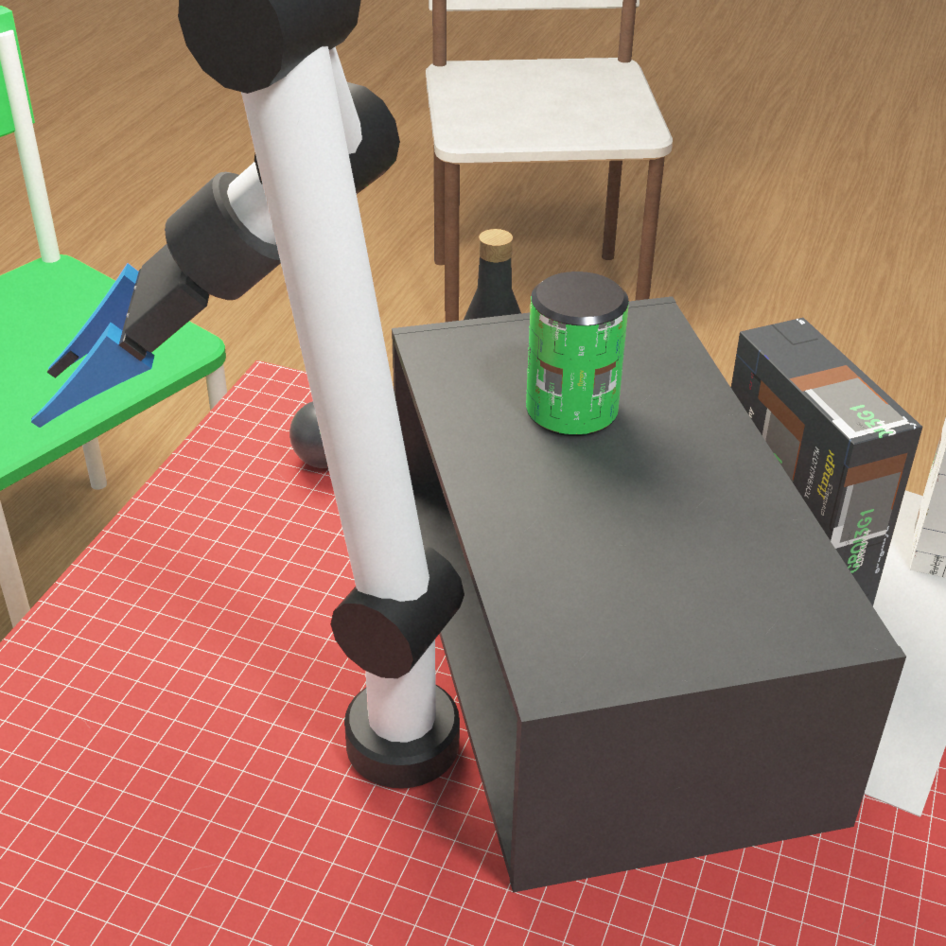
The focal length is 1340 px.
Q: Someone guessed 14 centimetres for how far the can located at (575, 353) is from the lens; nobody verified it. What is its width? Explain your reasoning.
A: Depth ≈ 102.3 cm
Edges: (529, 350), (622, 356)
Span in the image = √((622 − 529)² + (356 − 350)²) = 93 px
Actual span = depth × span in the image / focal length = 102.3 × 93 / 1340 = 7.1 cm
